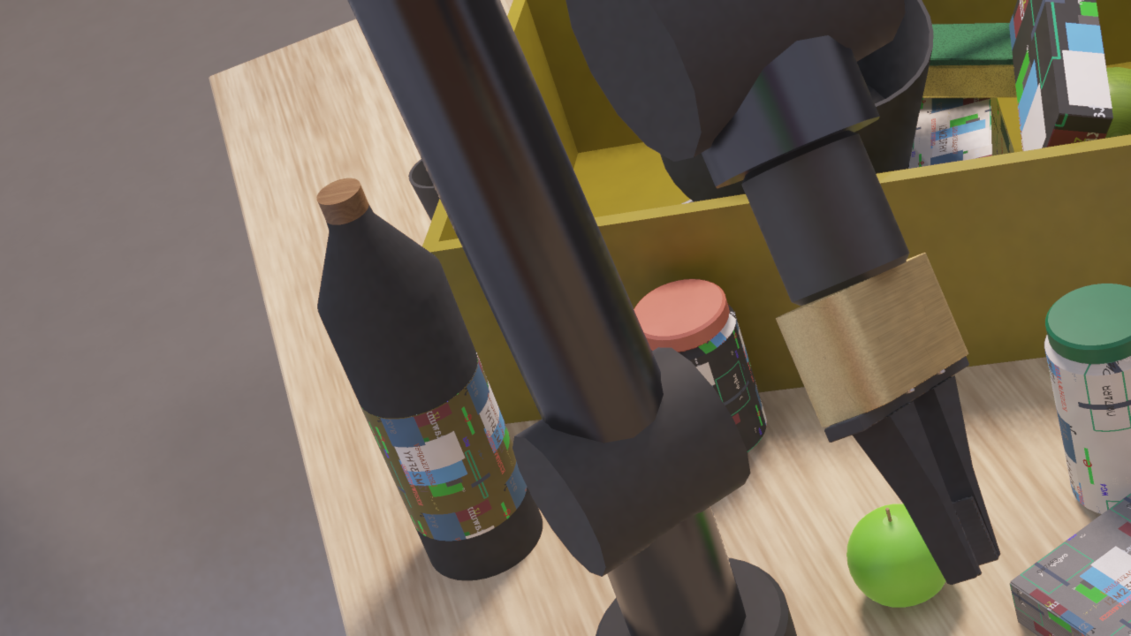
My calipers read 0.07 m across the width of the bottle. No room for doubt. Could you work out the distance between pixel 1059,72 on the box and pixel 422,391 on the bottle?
0.4 m.
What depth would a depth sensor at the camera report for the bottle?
1.06 m.
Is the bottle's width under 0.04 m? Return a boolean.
False
